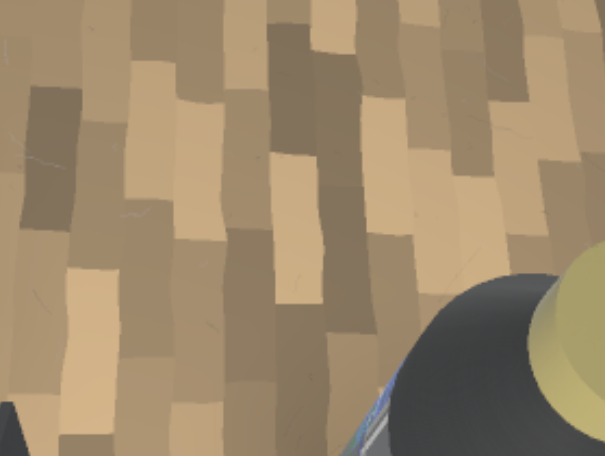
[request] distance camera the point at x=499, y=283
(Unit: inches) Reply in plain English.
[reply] Roughly 8.7 inches from the viewpoint.
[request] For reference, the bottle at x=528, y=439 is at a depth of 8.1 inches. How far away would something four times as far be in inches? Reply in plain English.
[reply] It works out to 32.4 inches.
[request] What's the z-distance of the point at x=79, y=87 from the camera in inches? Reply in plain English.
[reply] 14.6 inches.
